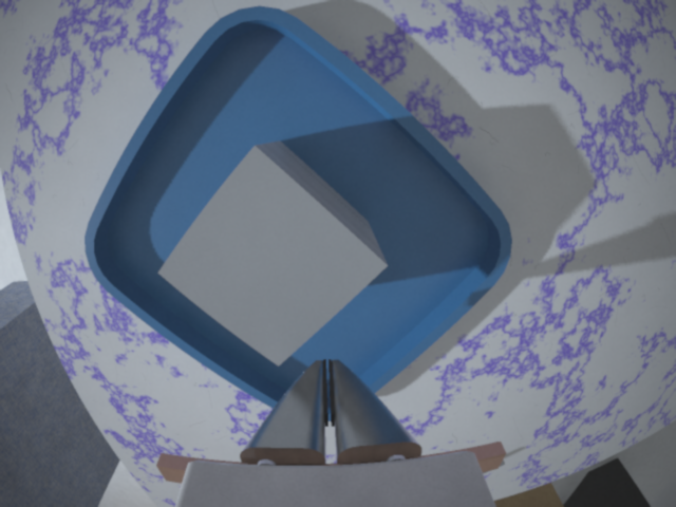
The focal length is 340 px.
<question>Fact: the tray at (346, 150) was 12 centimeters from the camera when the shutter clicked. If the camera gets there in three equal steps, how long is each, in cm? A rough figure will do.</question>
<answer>4</answer>
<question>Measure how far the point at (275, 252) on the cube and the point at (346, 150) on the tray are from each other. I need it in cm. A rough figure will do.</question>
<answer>5</answer>
